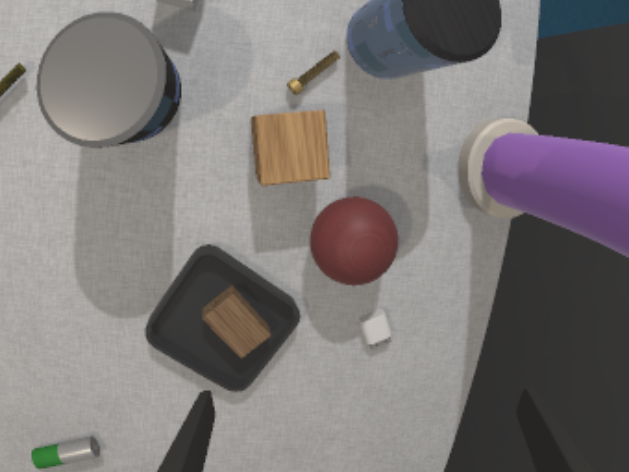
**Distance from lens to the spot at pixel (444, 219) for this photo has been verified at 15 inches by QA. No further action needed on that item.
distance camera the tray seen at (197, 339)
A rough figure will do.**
Depth: 14 inches.

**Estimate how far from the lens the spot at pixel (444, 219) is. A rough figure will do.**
15 inches from the camera.

